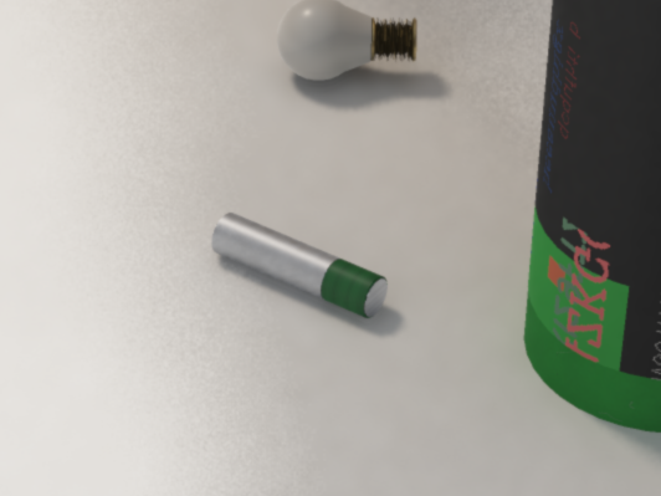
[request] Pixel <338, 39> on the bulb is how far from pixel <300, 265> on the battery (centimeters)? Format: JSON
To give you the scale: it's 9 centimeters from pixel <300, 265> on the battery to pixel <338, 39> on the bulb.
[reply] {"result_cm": 9}
